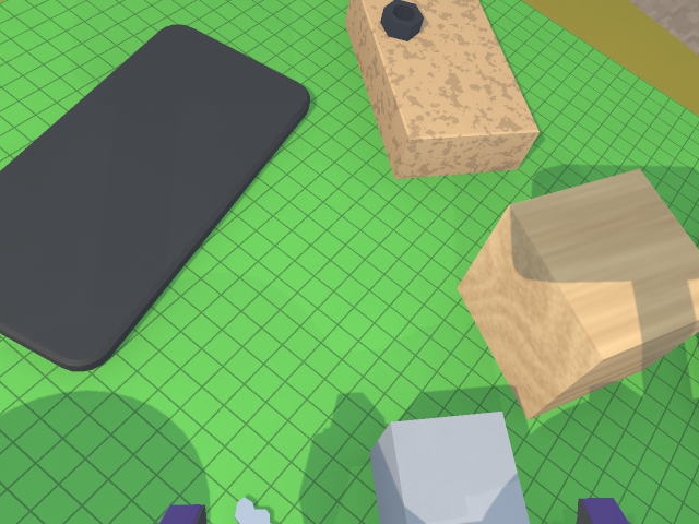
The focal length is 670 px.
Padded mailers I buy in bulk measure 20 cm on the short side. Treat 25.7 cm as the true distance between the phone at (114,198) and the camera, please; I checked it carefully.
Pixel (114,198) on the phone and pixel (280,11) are 14 cm apart.
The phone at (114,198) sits 25.7 cm from the camera.
